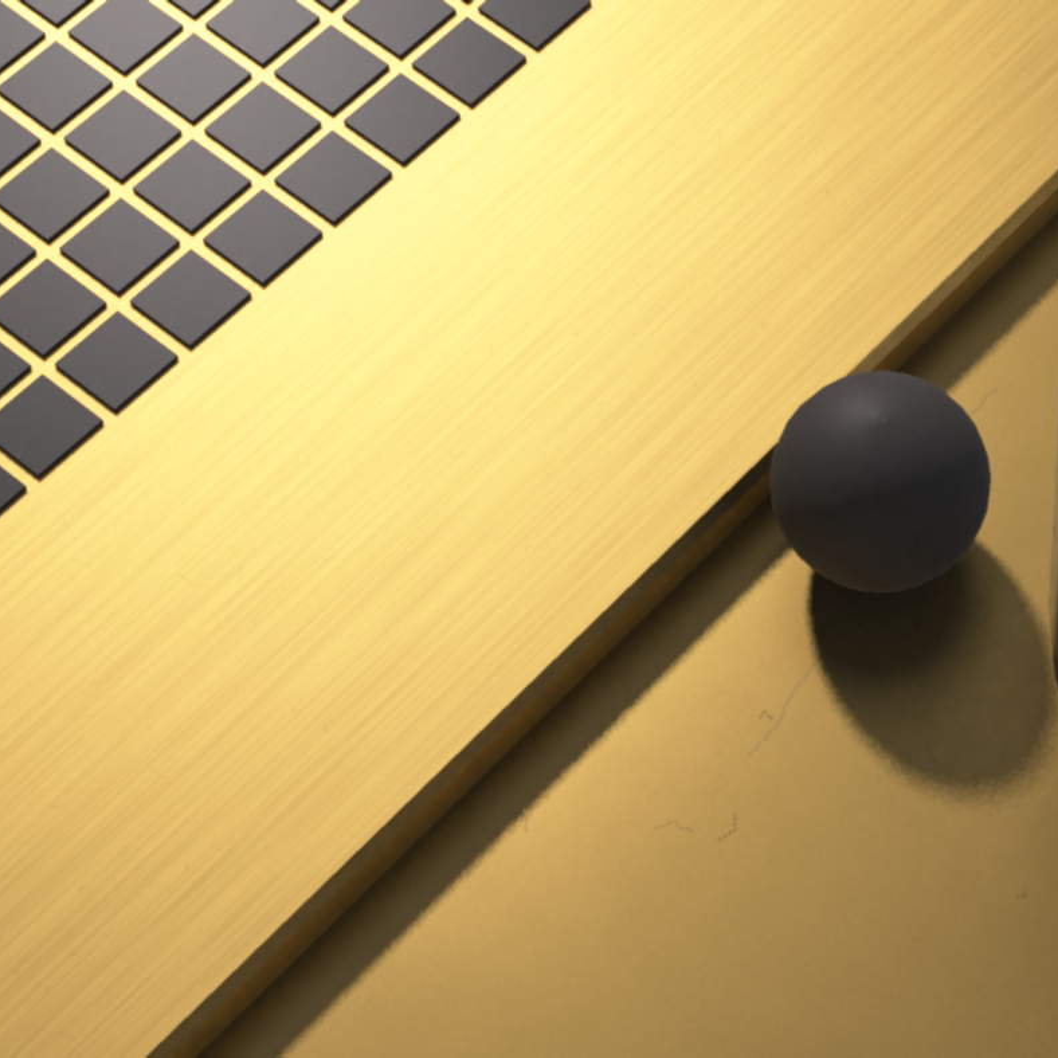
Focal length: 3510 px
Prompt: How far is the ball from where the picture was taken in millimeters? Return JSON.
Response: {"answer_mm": 613}

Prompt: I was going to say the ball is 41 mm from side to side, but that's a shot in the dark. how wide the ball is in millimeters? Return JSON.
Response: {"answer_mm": 39}

